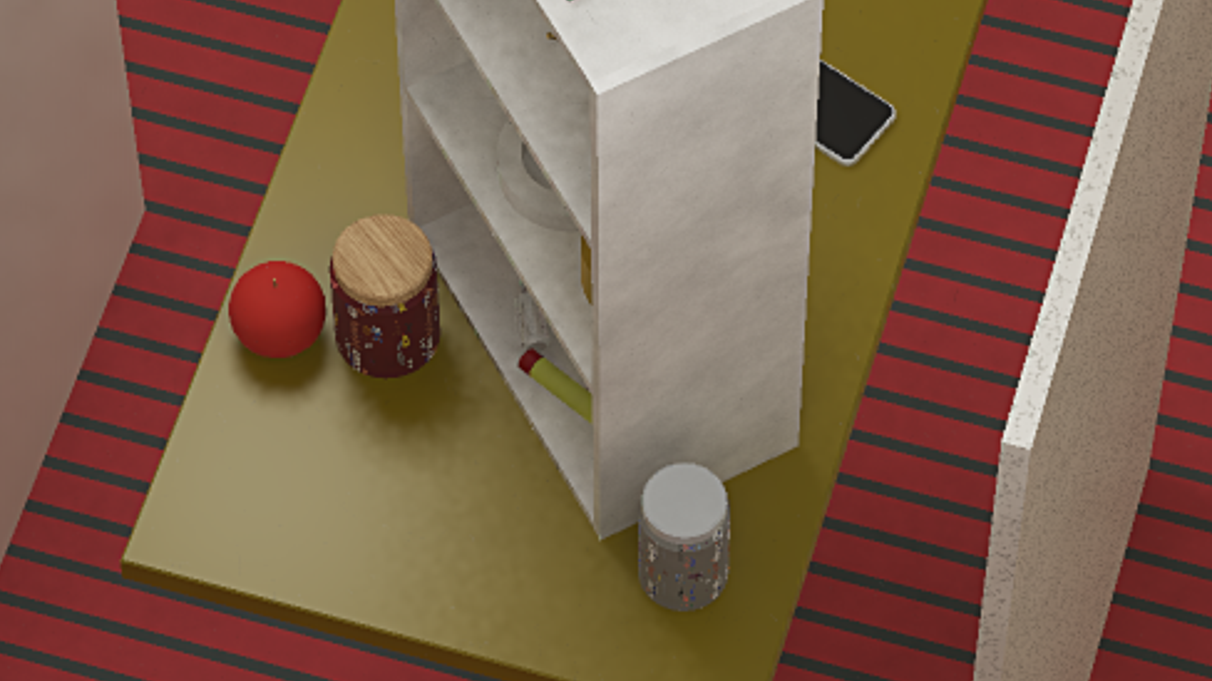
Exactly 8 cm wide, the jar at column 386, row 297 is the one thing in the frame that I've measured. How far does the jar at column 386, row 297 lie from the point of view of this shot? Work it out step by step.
True span = 8.0 cm (from the question)
Edges: (334, 295), (438, 295)
Span in pixels = 438 - 334 = 104 px
Focal length ≈ 5400 px
Distance = focal length · true span / span in pixels = 5400 · 8.0 / 104 = 415.4 cm
